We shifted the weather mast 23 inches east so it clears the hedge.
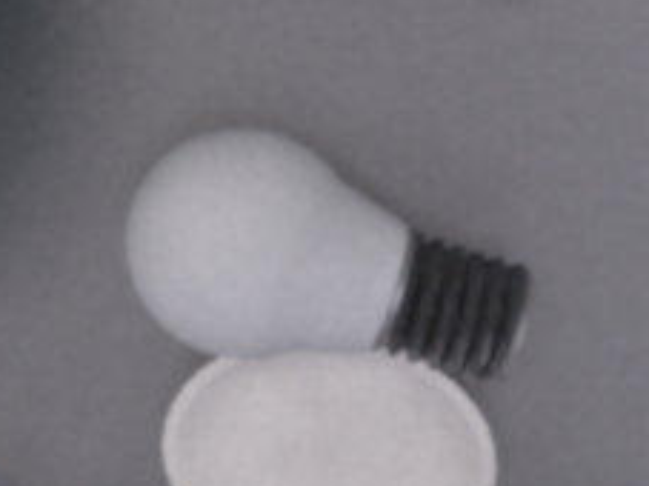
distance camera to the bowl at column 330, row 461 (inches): 9.2
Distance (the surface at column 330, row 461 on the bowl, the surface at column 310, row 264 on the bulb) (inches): 3.3
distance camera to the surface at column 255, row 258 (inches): 6.4
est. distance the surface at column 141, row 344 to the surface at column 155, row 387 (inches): 0.5
